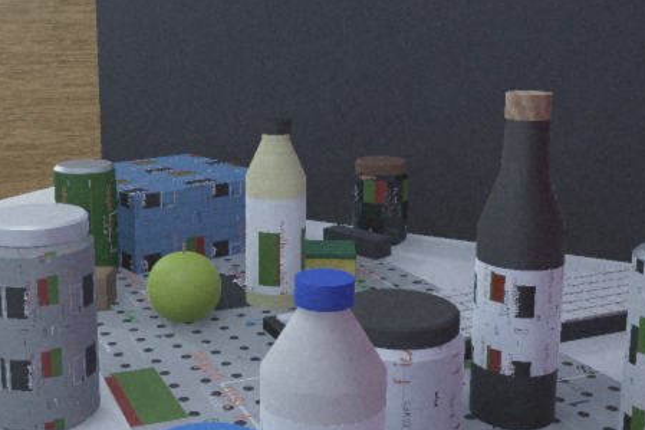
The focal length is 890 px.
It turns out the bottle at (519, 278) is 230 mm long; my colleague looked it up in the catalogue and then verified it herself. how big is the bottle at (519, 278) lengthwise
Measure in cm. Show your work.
Real size = 23.0 cm (given)
So the length is 23.0 cm.
